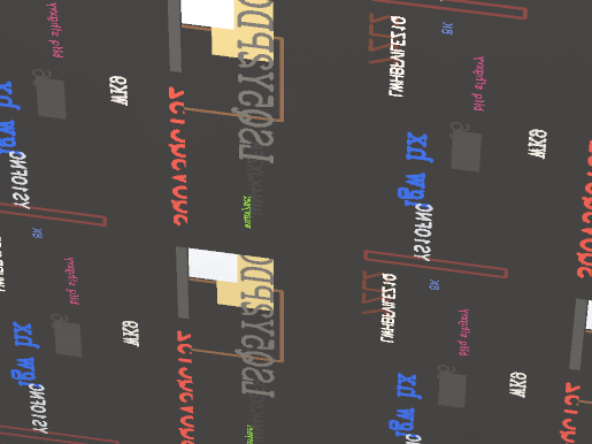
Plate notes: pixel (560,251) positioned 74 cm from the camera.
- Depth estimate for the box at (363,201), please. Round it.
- 74 cm
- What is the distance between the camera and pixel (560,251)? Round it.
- 74 cm
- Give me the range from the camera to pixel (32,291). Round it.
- 78 cm
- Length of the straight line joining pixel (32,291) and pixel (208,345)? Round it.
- 3 cm
